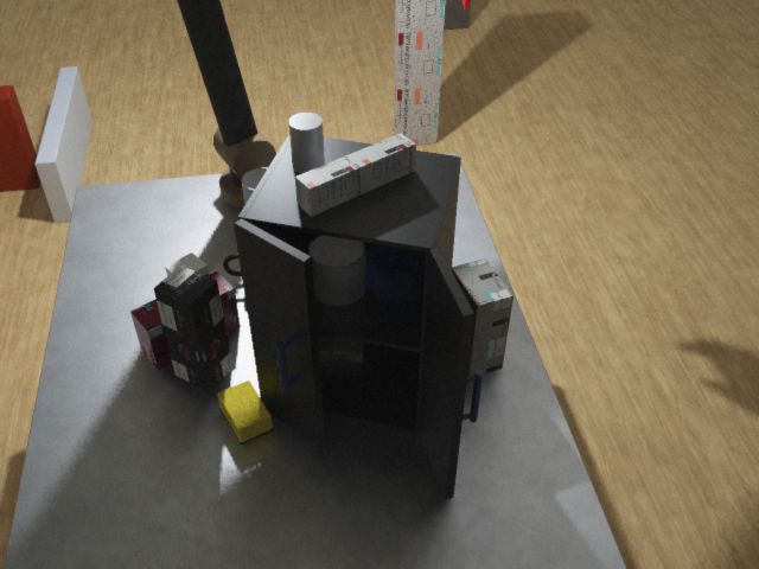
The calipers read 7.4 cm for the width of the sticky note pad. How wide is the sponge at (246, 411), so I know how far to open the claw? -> 6 cm
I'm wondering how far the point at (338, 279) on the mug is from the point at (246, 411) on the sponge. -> 27 cm
